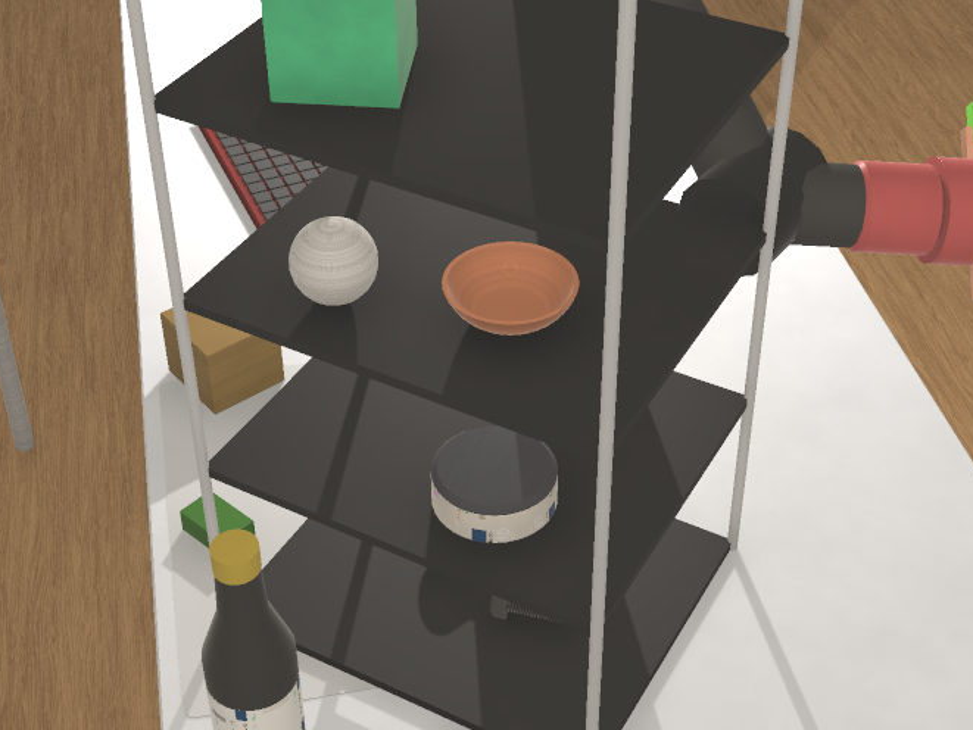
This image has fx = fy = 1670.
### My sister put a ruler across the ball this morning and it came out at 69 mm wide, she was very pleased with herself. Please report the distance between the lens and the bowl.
Around 1349 mm.

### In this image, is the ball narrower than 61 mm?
No.

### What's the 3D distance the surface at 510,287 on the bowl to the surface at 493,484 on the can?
Around 166 mm.

